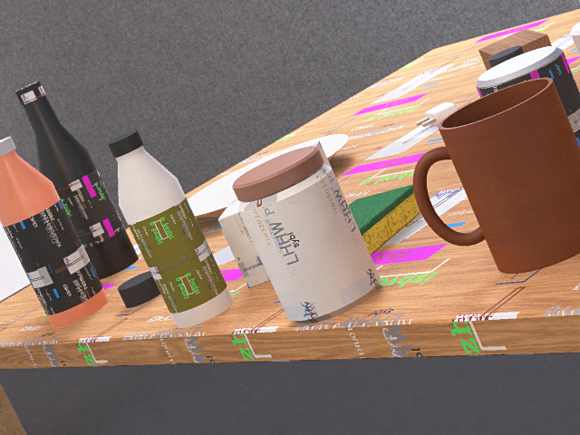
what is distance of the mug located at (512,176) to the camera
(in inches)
Around 39.9 inches.
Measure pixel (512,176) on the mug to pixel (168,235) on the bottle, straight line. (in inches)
Around 14.6 inches.
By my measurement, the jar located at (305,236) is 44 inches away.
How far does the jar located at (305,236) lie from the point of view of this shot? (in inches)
44 inches.
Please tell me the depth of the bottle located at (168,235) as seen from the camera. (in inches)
Around 50.4 inches.
